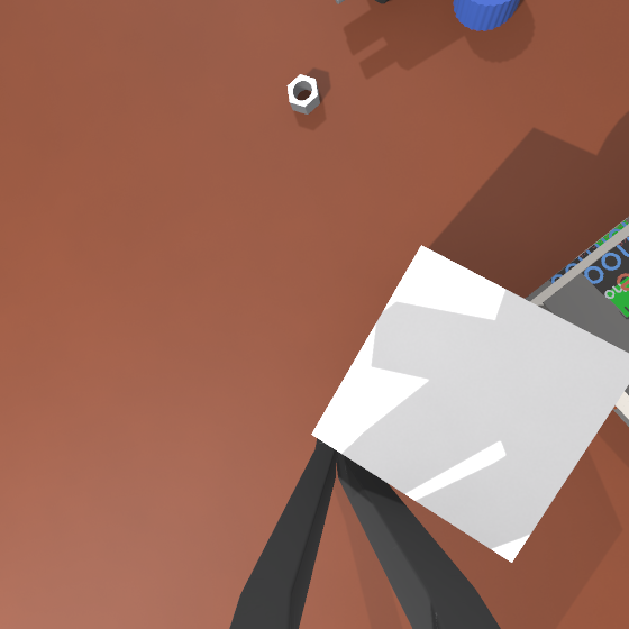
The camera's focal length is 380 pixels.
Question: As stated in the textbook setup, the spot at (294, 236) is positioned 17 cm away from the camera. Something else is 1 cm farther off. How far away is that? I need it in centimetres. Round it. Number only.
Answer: 18

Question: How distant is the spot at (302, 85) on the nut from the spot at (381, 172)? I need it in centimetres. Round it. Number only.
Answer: 5

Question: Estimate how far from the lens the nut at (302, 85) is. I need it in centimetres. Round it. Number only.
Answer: 17

